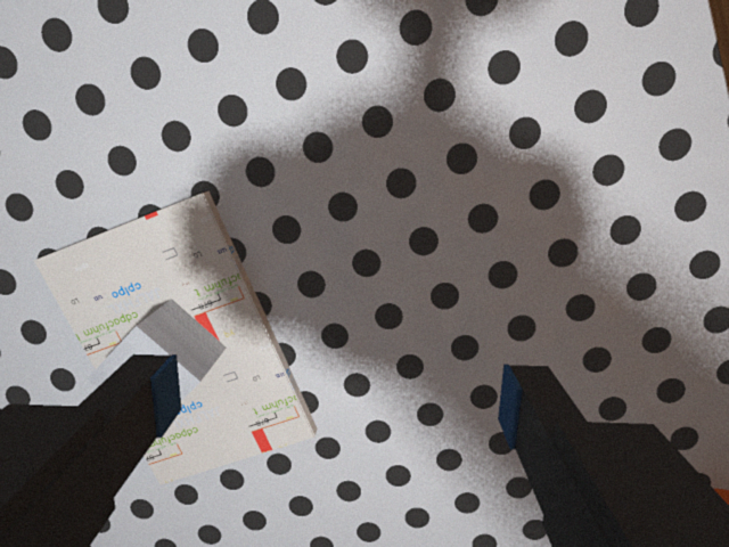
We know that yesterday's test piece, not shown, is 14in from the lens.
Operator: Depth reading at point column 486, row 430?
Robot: About 16.8in
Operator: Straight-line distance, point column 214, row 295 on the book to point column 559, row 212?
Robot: About 10.6in
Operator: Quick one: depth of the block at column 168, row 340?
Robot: About 14in
